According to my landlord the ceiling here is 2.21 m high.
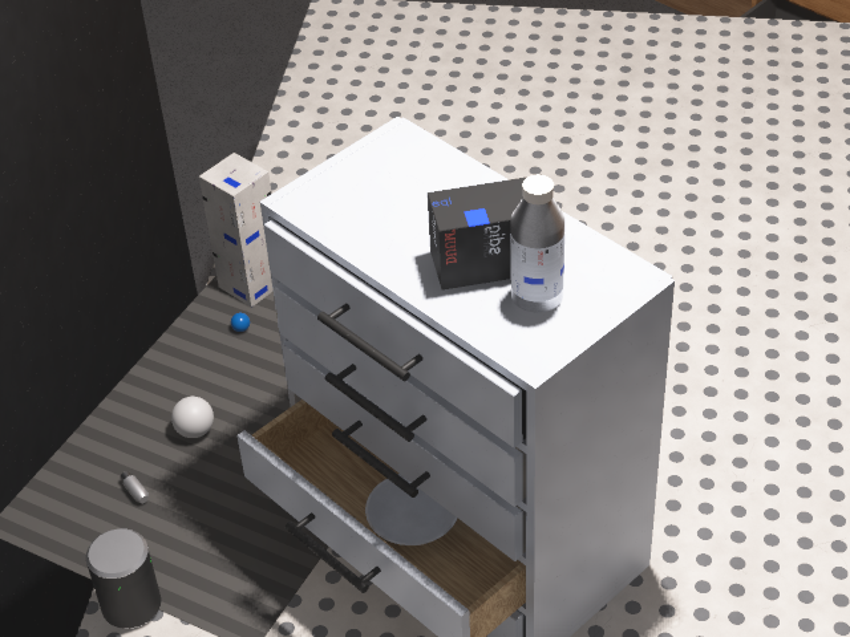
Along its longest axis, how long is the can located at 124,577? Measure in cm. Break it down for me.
Distance from the camera ≈ 194.7 cm
Opposite edges: (110, 532), (137, 626)
Size in the image = √((137 − 110)² + (626 − 532)²) = 98 px
Focal length ≈ 1610 px
Real size = distance from the camera × size in the image / focal length = 194.7 × 98 / 1610 = 11.9 cm
